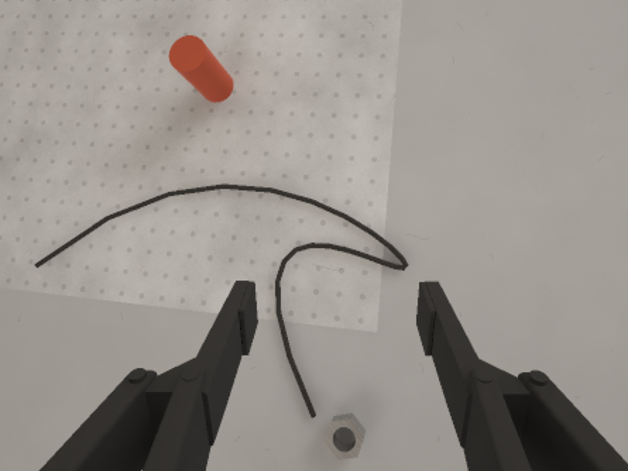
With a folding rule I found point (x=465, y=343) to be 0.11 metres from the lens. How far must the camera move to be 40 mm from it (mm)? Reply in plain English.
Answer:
That would be 70 mm.
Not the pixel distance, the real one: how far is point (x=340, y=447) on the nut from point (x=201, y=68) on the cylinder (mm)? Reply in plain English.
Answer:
I get 188 mm.
